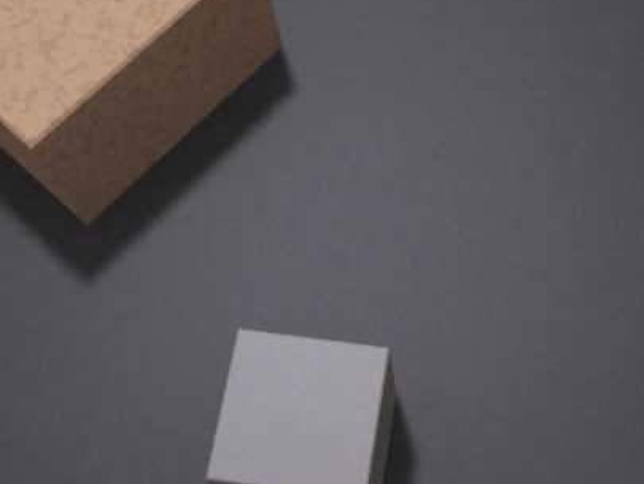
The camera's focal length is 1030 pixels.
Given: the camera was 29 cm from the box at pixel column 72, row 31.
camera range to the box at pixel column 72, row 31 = 29 cm
